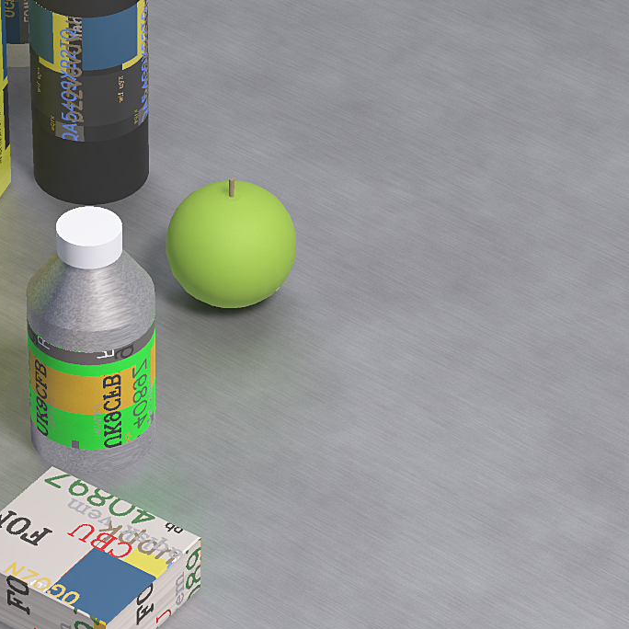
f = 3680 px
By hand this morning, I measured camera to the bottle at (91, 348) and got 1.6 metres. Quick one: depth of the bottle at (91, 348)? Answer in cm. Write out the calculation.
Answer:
Depth ≈ 160.0 cm (from the question)
No estimate is needed, so the answer is 160.0 cm.
